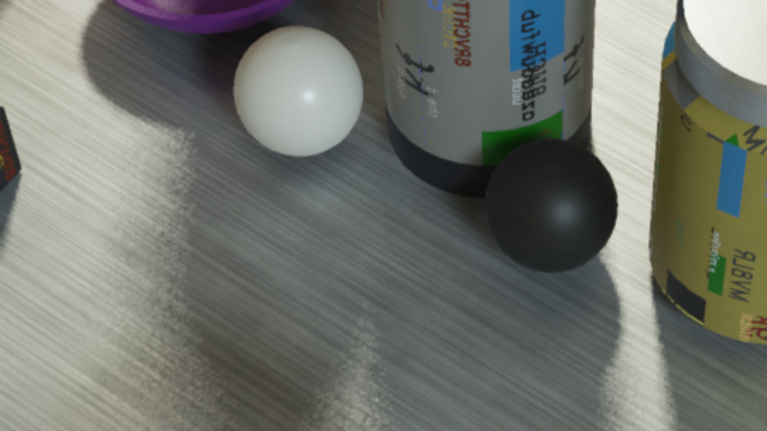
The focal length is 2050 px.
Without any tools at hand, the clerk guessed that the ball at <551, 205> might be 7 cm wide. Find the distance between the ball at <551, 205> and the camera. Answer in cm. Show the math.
True span ≈ 3.8 cm
Endpoints: (486, 205), (617, 205)
Span in pixels = 617 - 486 = 131 px
Depth = focal length · true span / span in pixels = 2050 · 3.8 / 131 = 59.5 cm
